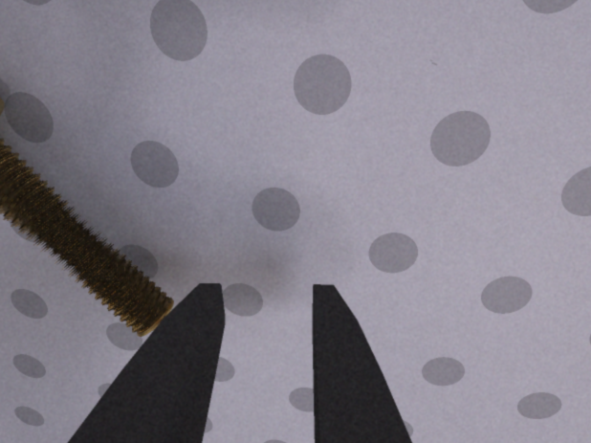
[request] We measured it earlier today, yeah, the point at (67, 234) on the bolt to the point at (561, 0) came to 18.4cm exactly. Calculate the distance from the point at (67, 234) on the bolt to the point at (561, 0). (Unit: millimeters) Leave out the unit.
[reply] 184
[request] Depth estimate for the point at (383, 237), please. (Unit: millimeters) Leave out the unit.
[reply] 165
